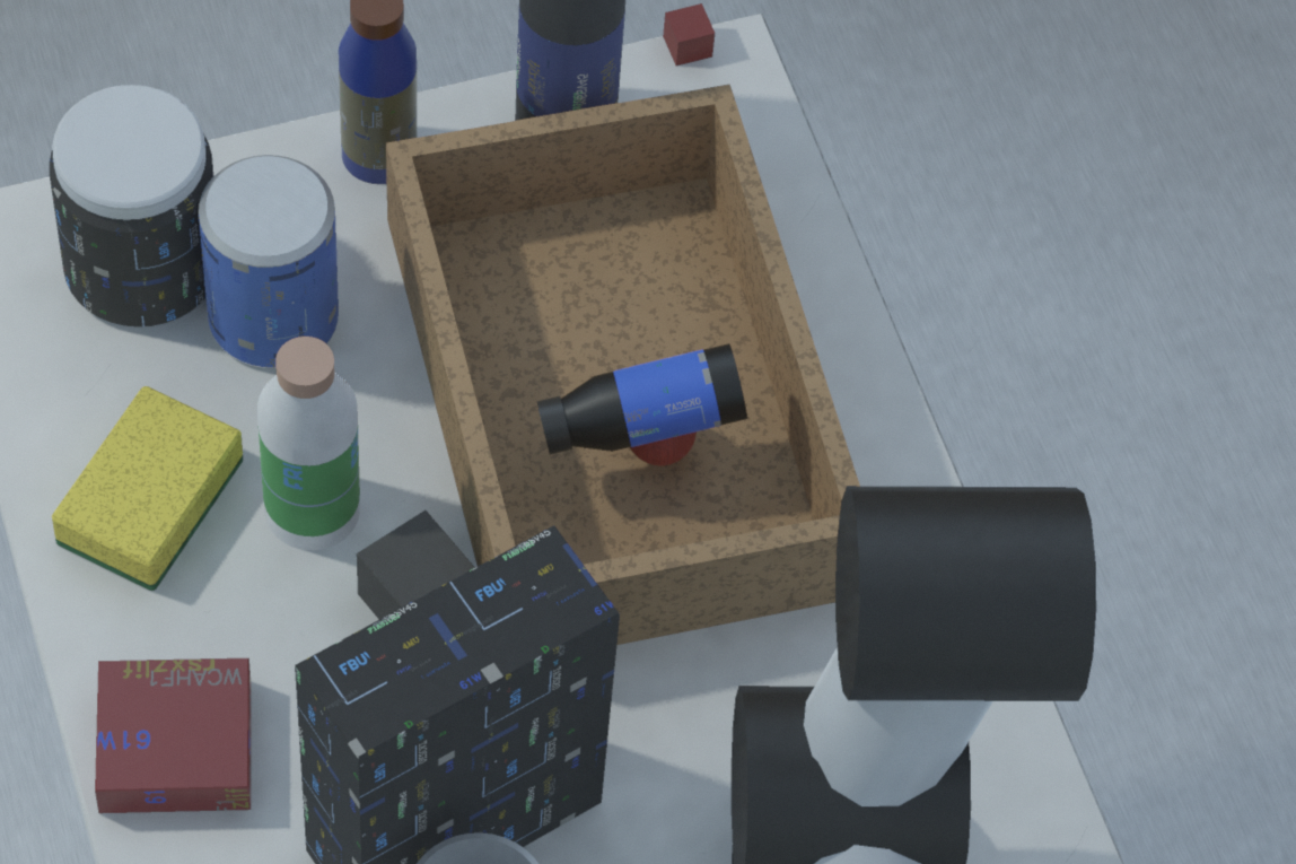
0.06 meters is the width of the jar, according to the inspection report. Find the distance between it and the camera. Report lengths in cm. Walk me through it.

Real span: about 6.0 cm (your figure)
Opposite edges: (56, 214), (200, 198)
Span in pixels = sqrt((200 - 56)^2 + (214 - 198)^2) = 145 px
Focal length: about 3670 px
Distance = focal length * real span / span in pixels = 3670 * 6.0 / 145 = 151.9 cm
